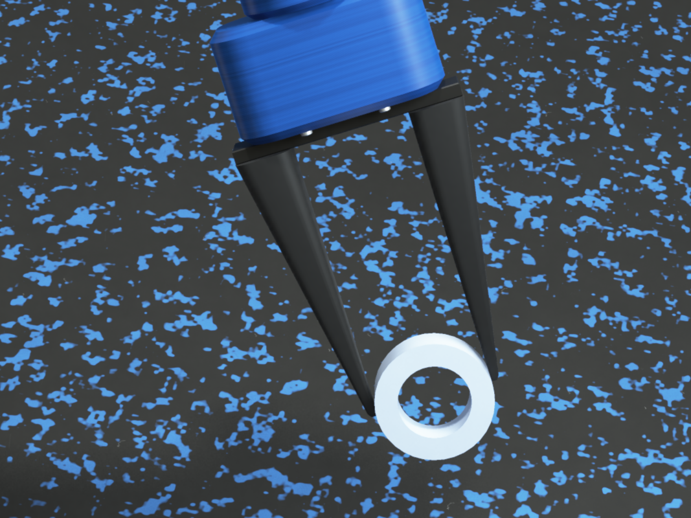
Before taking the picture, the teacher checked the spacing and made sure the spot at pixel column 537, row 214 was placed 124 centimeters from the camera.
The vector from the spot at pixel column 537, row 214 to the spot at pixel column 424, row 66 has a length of 44 centimeters.
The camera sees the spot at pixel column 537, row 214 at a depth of 124 centimeters.
